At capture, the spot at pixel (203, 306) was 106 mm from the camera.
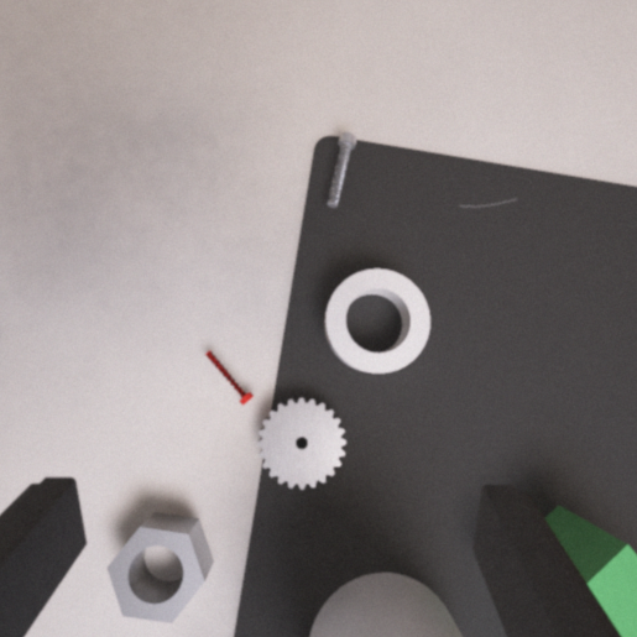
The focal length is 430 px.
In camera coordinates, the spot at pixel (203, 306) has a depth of 106 mm.
